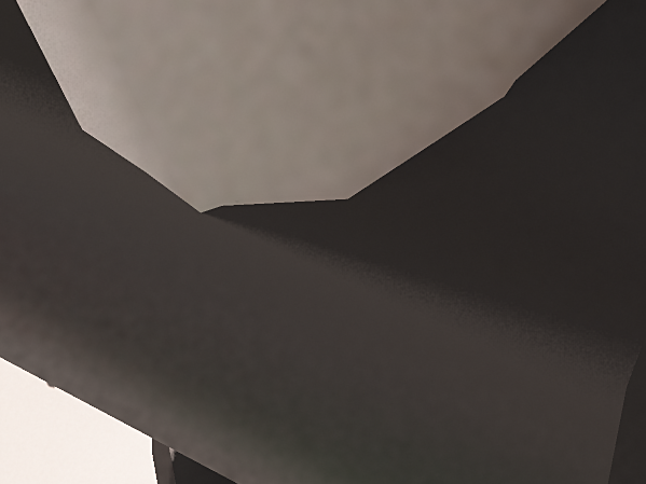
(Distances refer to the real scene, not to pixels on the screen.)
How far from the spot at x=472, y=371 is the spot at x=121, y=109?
Somewhere around 39 millimeters.

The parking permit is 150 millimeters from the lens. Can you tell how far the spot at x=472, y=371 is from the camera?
That's 163 millimeters.

